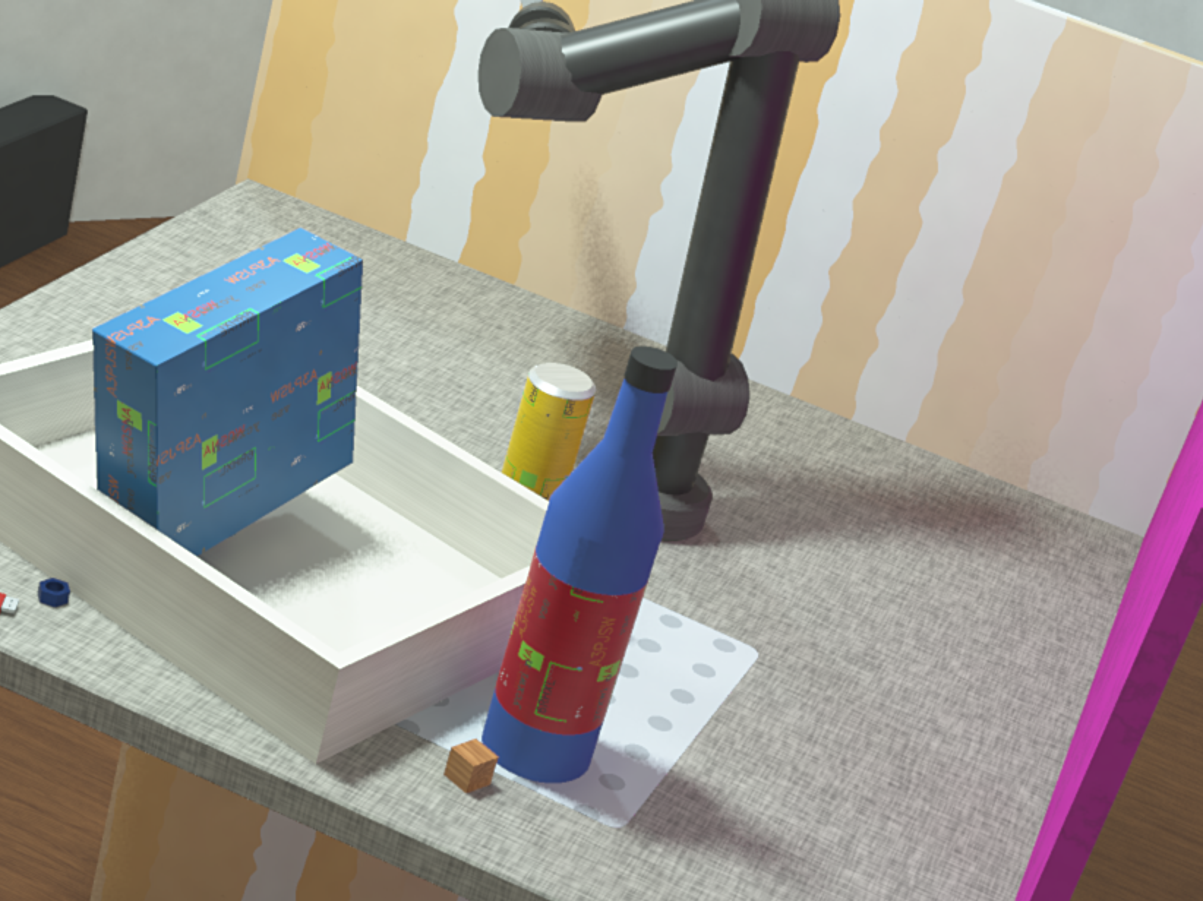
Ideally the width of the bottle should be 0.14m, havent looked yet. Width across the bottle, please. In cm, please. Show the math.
Depth: about 149.0 cm
Endpoints: (536, 546), (647, 580)
Apparent span = sqrt((647 - 536)^2 + (580 - 546)^2) = 116 px
Focal length: about 2340 px
Real span = depth * apparent span / focal length = 149.0 * 116 / 2340 = 7.4 cm
